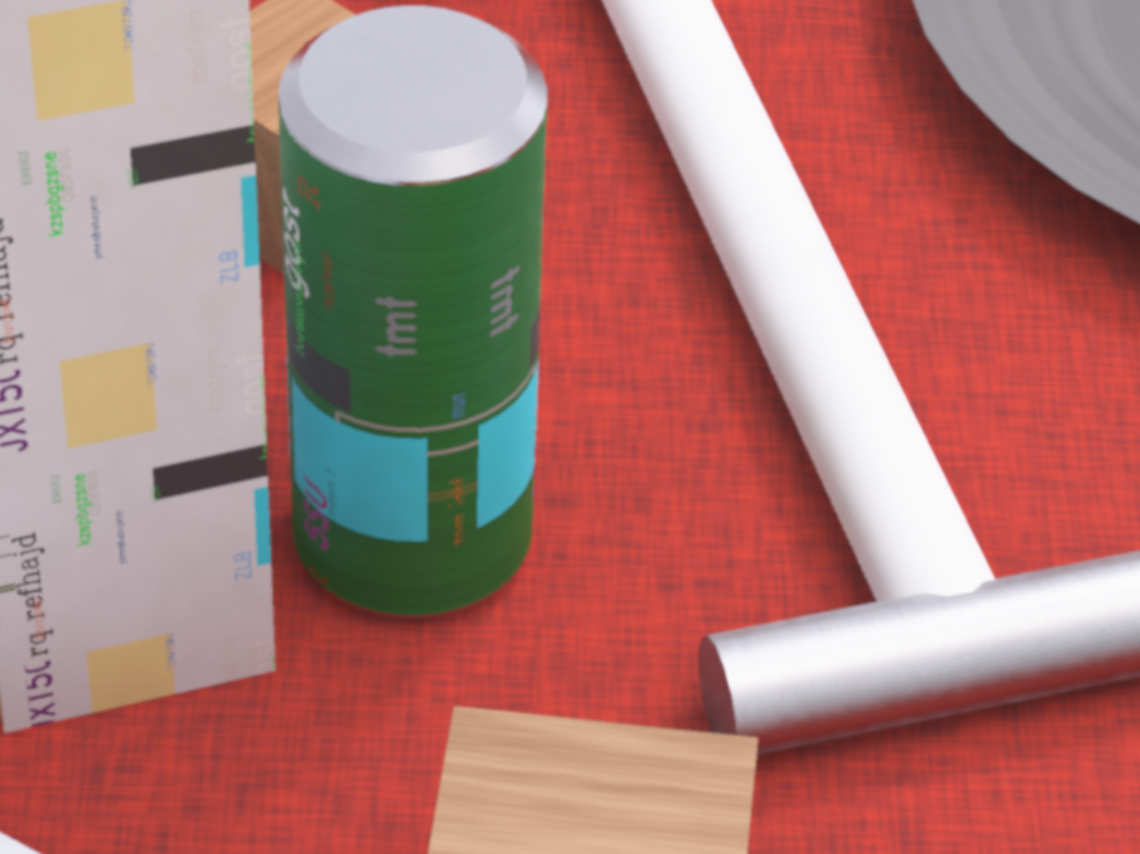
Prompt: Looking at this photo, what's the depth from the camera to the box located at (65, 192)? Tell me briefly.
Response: Around 66.5 centimeters.

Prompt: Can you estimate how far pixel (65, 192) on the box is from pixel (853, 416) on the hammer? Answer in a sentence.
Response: I get 21.2 centimeters.

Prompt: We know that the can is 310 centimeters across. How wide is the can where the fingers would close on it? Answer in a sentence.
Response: Roughly 5.2 centimeters. The 310 centimeters figure must have the wrong number or unit.

